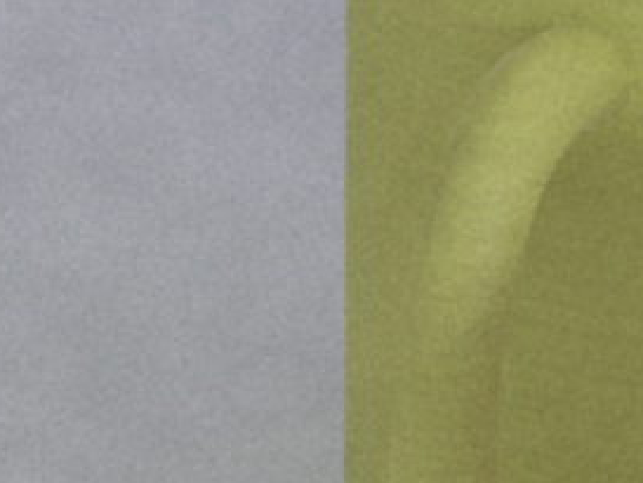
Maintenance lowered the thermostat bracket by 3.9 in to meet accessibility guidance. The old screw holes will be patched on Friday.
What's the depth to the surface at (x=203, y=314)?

roughly 30.5 in

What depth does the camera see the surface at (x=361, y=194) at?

roughly 27 in

